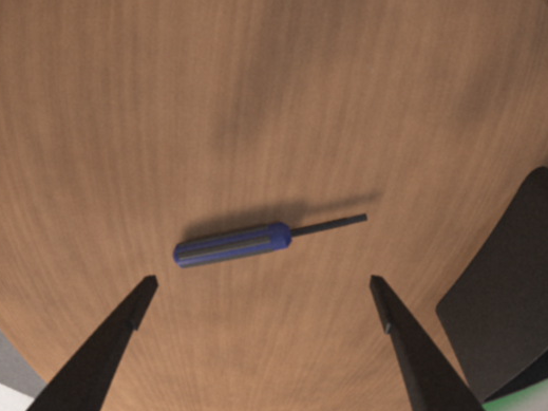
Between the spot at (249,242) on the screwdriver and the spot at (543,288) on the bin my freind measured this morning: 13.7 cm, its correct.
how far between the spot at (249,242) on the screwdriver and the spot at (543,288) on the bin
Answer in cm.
13.7 cm.
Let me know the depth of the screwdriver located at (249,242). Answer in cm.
11.8 cm.
